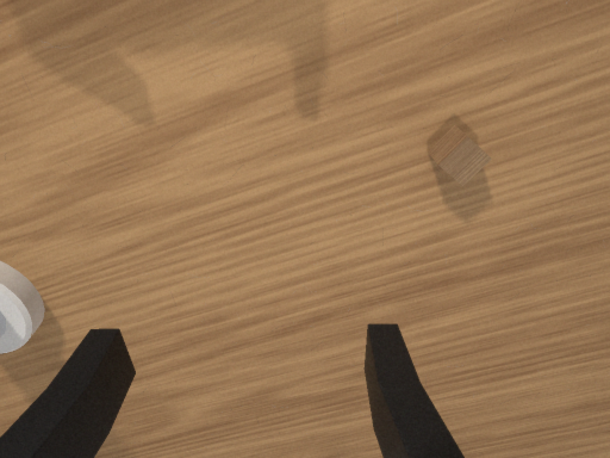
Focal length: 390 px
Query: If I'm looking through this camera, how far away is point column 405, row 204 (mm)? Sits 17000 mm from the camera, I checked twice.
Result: 17000 mm can't be right. It looks like about 274 mm.
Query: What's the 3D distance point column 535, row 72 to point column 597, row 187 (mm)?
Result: Around 100 mm, point to point.
